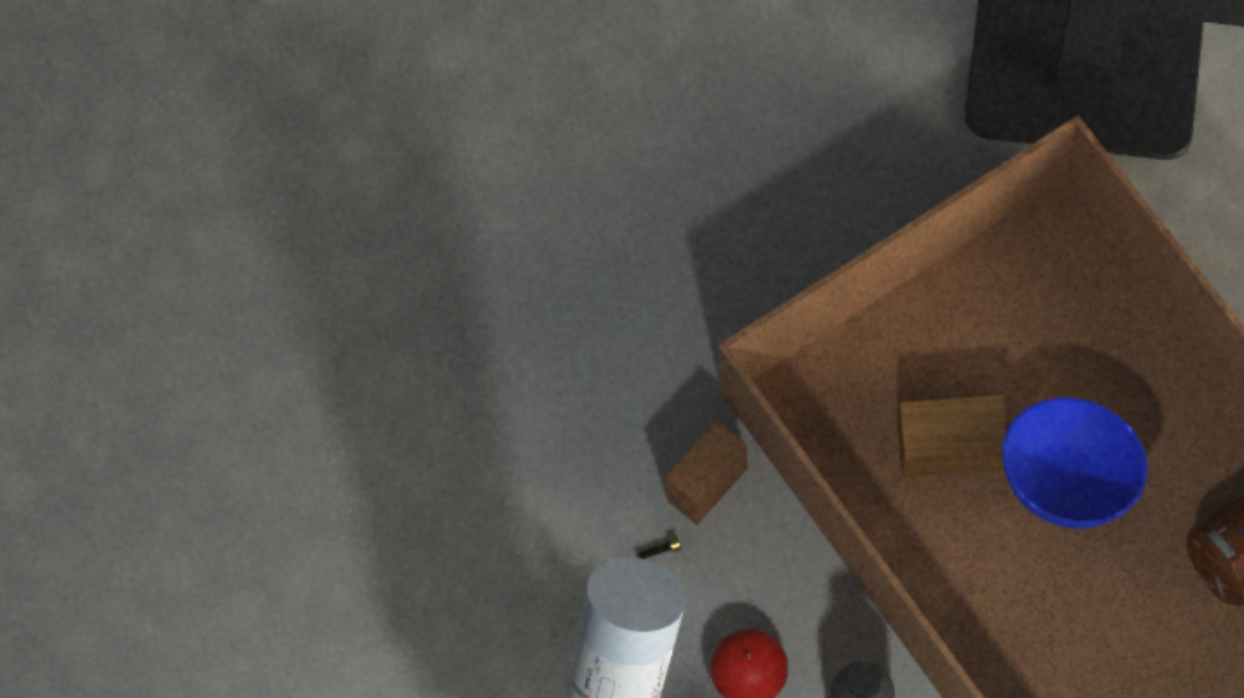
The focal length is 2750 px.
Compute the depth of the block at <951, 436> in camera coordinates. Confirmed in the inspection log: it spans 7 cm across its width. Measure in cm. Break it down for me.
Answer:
Physical span = 7.0 cm, as given
Endpoints: (950, 400), (955, 473)
Span in pixels = sqrt((955 - 950)^2 + (473 - 400)^2) = 73 px
Distance = focal length * physical span / span in pixels = 2750 * 7.0 / 73 = 263.7 cm
